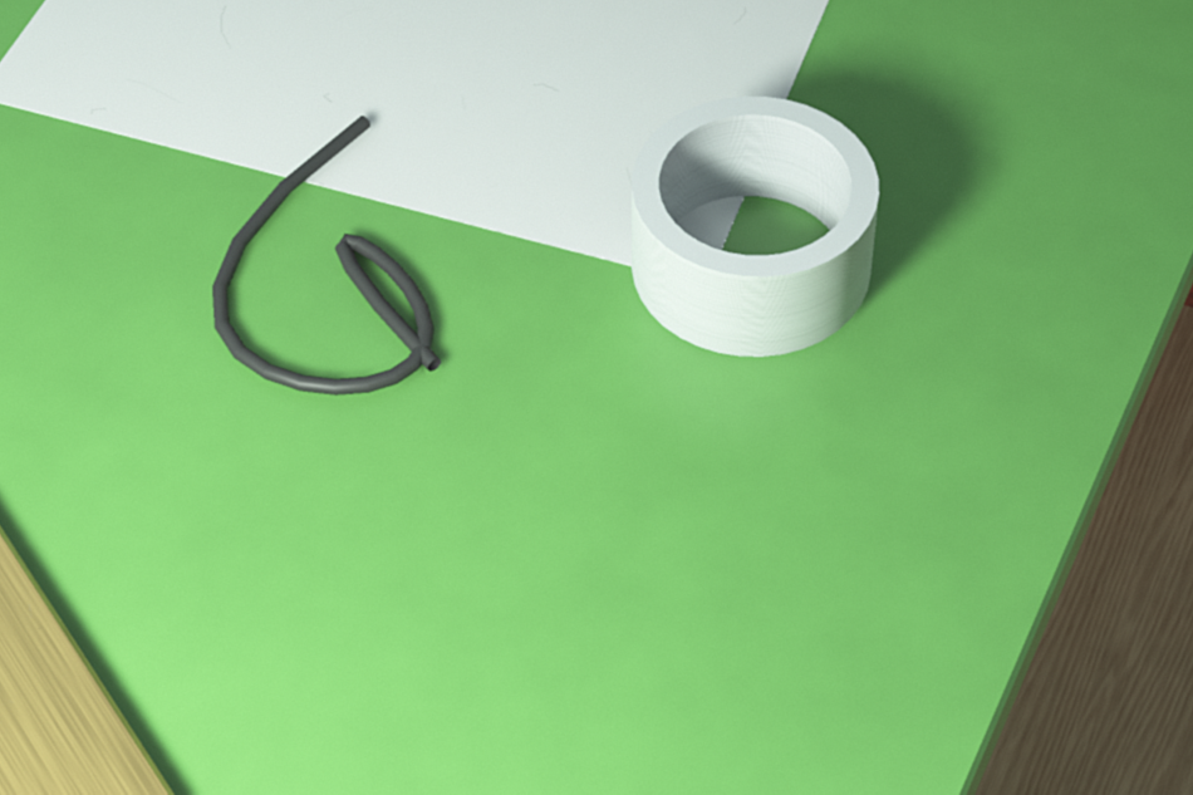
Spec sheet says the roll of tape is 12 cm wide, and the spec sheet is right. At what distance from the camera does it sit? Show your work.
Real span ~ 12.0 cm (from the question)
Edge pixels: (632, 226), (874, 226)
Span in pixels = 874 - 632 = 242 px
Focal length ~ 2530 px
Depth = focal length * real span / span in pixels = 2530 * 12.0 / 242 = 125.5 cm
